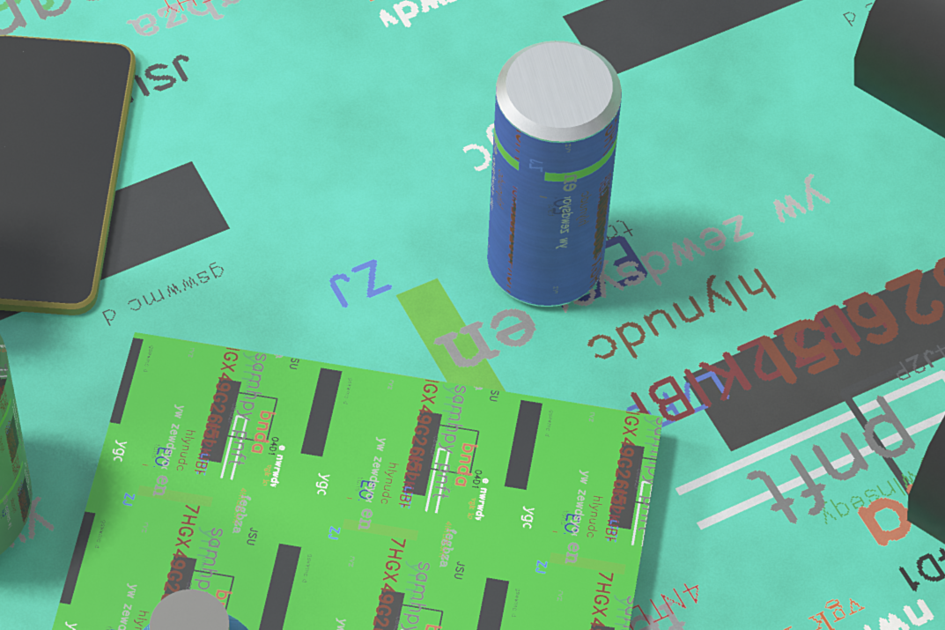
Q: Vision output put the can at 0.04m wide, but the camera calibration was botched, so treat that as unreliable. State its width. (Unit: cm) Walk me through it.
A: Distance ≈ 133.1 cm
Endpoints: (492, 170), (612, 177)
Span in the image = √((612 − 492)² + (177 − 170)²) = 120 px
Focal length ≈ 3100 px
Physical span = distance × span in the image / focal length = 133.1 × 120 / 3100 = 5.2 cm
